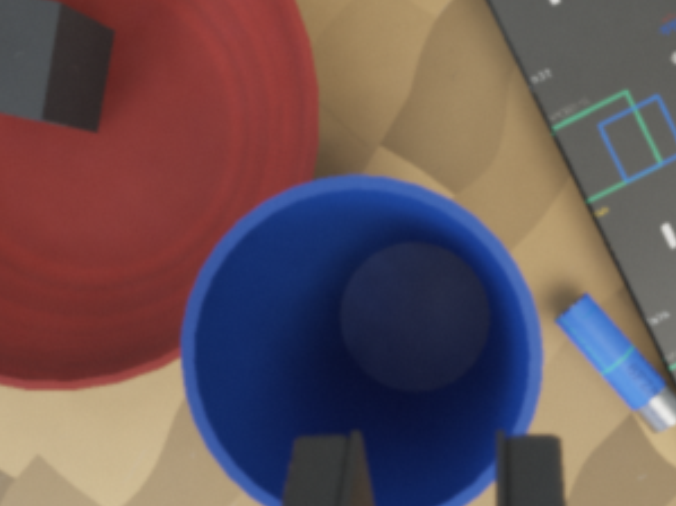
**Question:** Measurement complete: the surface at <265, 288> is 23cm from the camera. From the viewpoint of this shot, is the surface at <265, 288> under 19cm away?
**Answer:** No.

